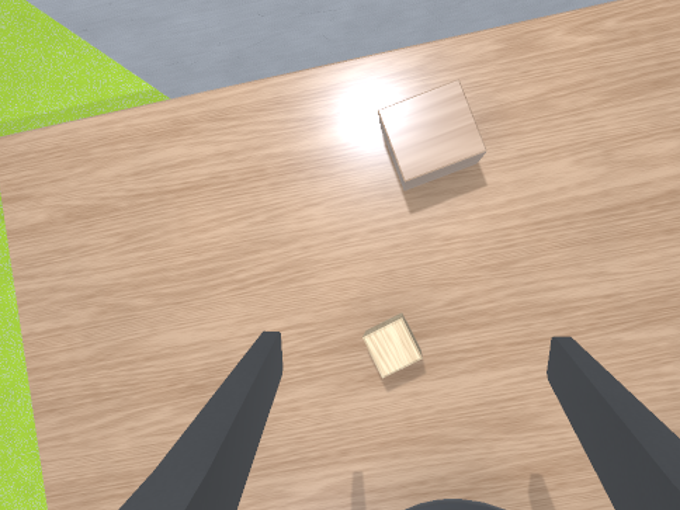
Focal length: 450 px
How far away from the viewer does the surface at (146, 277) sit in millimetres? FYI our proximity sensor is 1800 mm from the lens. About 330 mm from the camera.
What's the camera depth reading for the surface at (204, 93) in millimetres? It's about 324 mm away.
